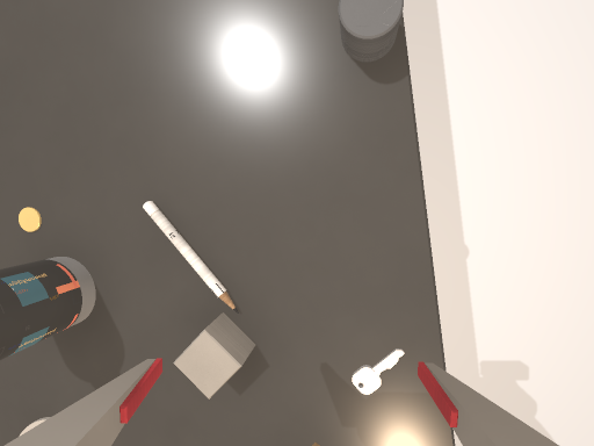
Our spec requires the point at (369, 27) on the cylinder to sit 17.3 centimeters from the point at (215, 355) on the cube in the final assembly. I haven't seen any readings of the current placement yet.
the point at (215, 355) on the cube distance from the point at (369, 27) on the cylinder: 23.3 centimeters
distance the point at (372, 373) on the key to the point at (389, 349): 2.2 centimeters
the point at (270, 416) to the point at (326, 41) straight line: 28.9 centimeters
